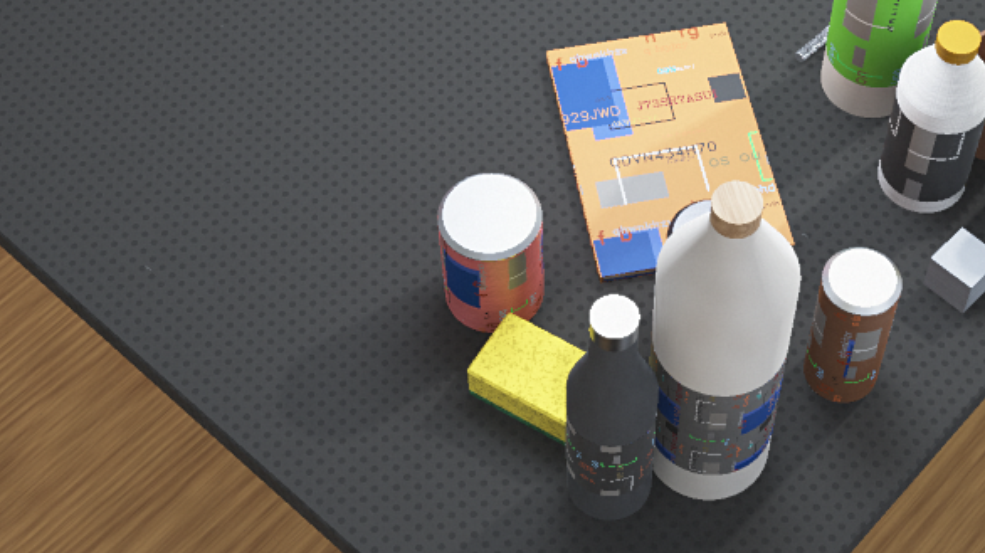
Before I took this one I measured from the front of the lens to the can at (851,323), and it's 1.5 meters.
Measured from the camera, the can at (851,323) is 1.5 meters away.
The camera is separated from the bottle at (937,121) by 1.6 meters.
